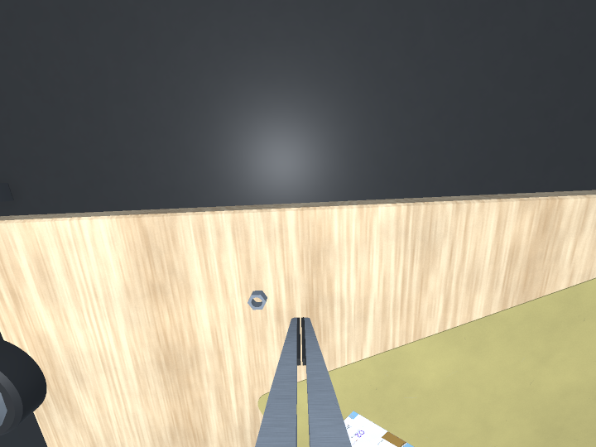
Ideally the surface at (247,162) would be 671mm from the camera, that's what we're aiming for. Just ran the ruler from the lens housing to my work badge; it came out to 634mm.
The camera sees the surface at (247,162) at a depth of 750mm.
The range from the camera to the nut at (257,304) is 174mm.
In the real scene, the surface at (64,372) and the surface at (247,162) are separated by 653mm, point to point.
